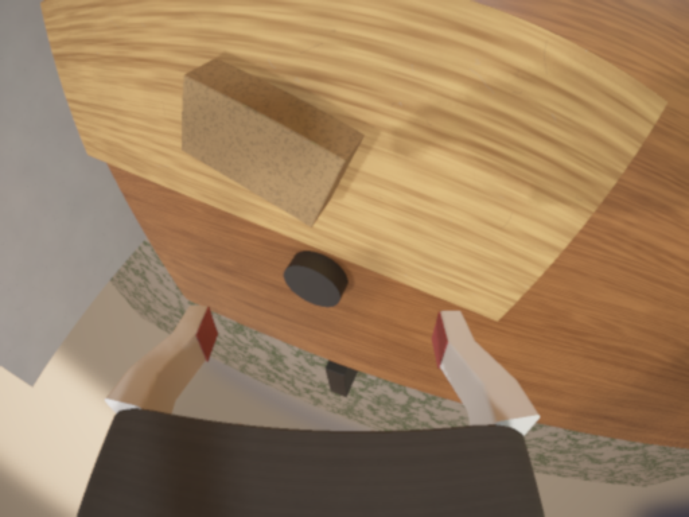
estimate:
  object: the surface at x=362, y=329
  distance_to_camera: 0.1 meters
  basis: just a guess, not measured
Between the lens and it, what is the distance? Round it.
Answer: 0.38 meters.
